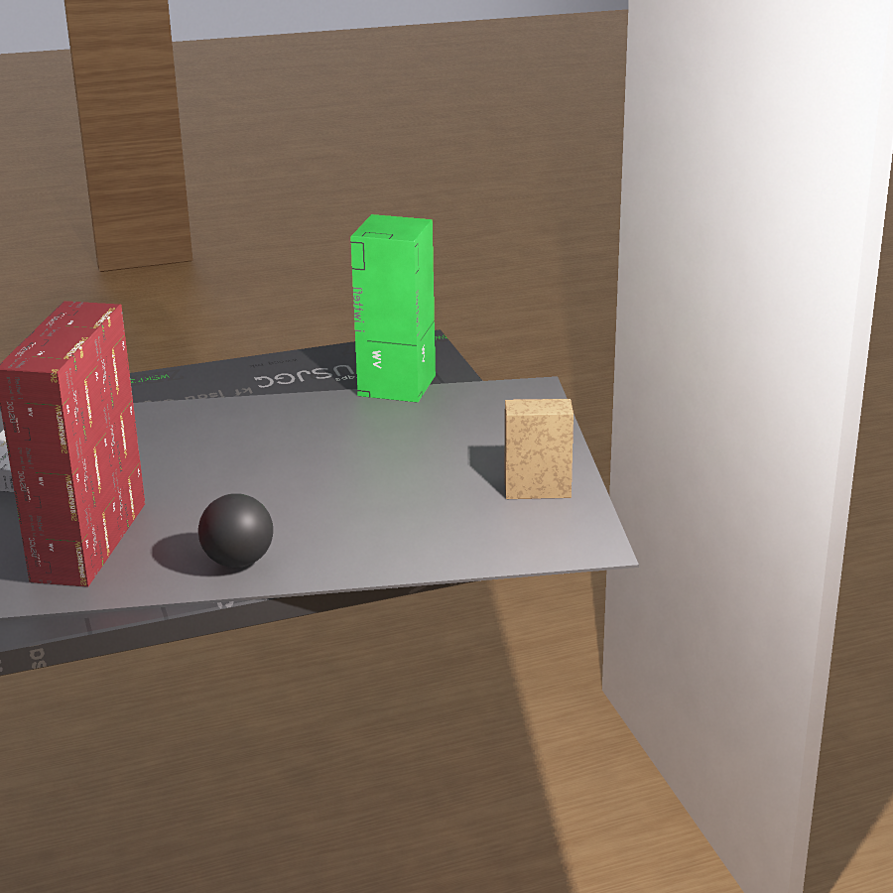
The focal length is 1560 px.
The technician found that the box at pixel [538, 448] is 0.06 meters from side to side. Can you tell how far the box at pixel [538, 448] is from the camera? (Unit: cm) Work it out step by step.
Actual span = 6.0 cm (given)
Edge pixels: (505, 448), (572, 448)
Span in the image = 572 - 505 = 67 px
Distance from the camera = focal length * actual span / span in the image = 1560 * 6.0 / 67 = 139.7 cm
